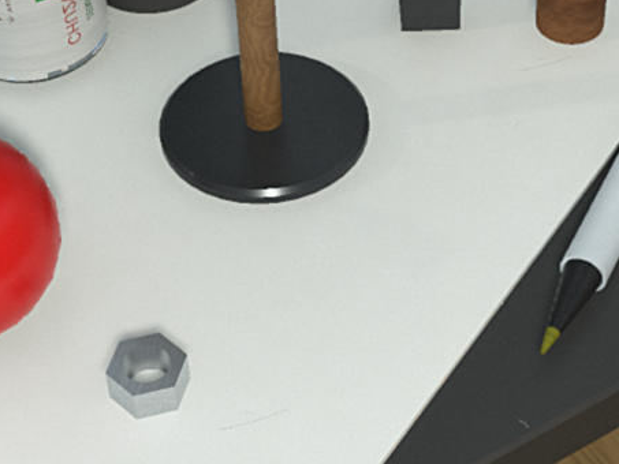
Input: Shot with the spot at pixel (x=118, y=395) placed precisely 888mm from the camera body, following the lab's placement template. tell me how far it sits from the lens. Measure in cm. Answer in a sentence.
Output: The spot at pixel (x=118, y=395) has a depth from the camera of 88.8 cm.
